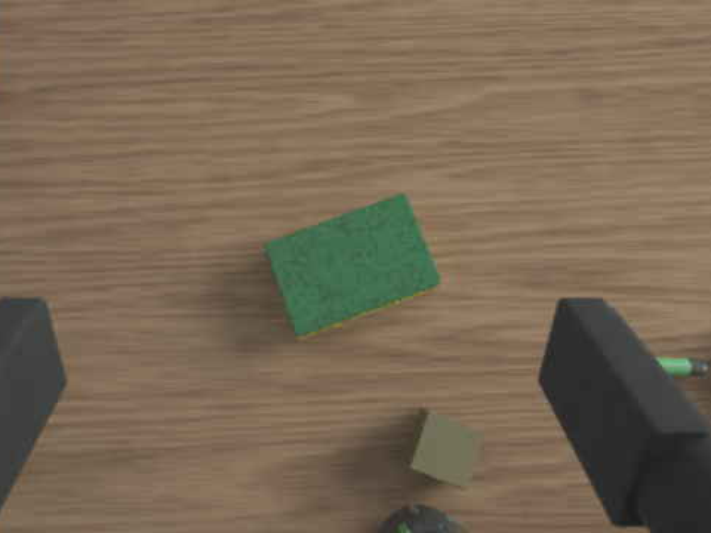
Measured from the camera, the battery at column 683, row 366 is 0.36 m away.
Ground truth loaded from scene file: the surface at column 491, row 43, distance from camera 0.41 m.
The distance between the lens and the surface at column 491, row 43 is 0.41 m.
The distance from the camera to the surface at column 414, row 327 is 0.37 m.
